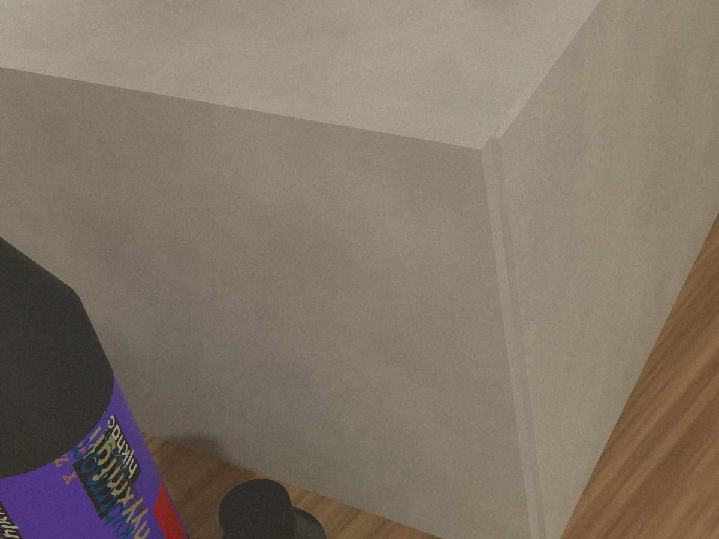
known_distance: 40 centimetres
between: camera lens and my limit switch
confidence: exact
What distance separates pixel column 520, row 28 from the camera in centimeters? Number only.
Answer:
43.3
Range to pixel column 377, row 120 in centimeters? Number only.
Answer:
40.2
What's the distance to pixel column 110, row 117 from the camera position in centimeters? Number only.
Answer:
46.8
